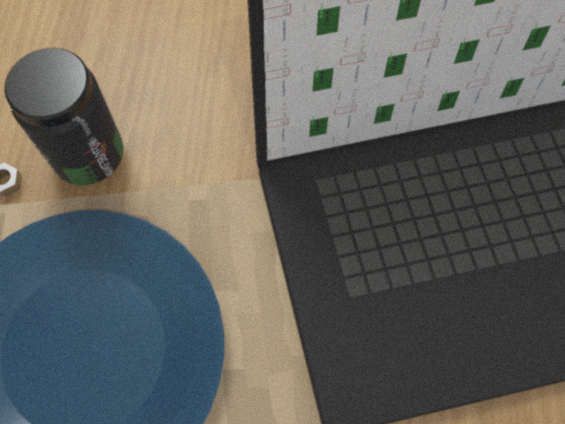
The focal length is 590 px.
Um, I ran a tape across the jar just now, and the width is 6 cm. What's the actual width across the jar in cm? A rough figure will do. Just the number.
6
